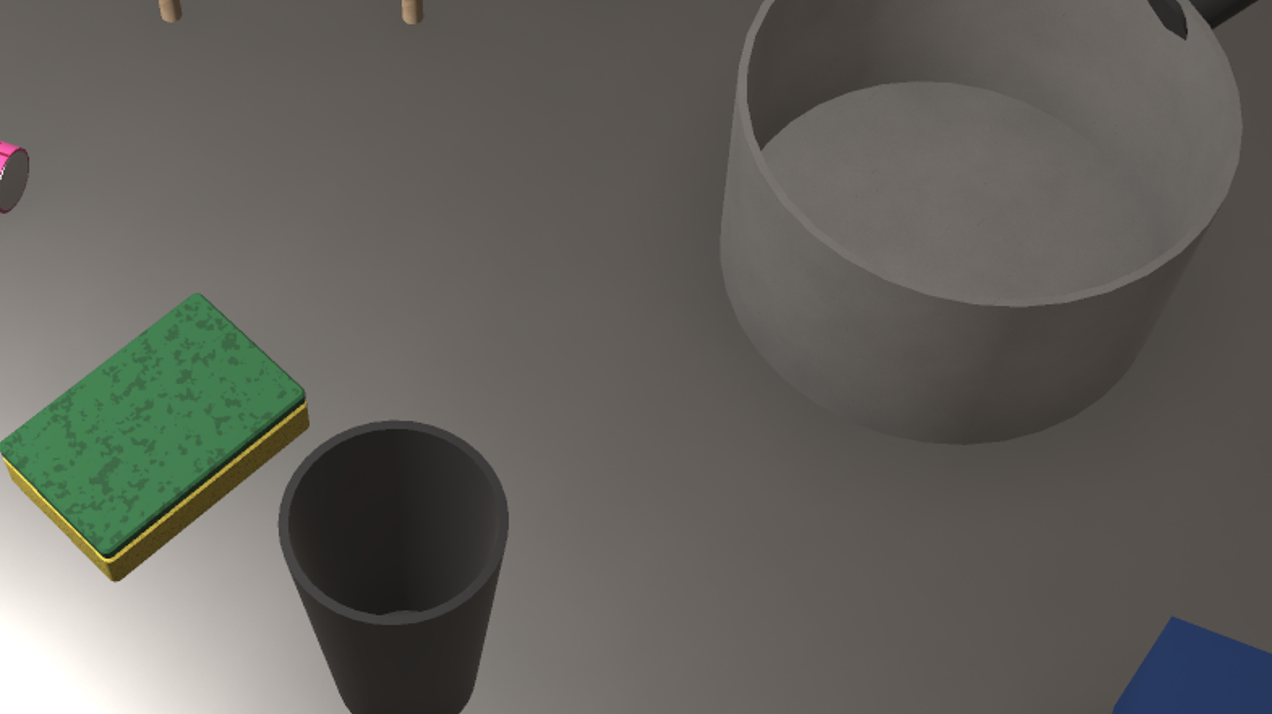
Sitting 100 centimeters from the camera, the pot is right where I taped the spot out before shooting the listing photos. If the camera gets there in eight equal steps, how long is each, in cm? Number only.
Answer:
12.5
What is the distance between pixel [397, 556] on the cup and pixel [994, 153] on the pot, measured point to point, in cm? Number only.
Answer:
34.7
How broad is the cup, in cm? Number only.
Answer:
7.7
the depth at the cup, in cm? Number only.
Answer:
86.4
